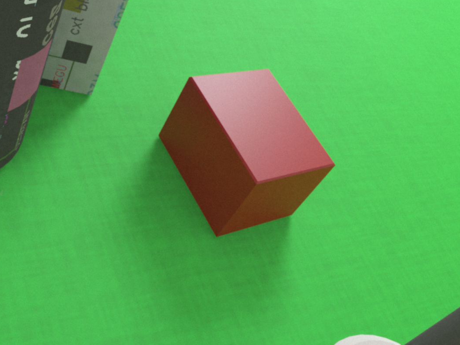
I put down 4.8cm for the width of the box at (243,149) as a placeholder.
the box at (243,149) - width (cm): 6.3
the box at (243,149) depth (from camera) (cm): 27.6
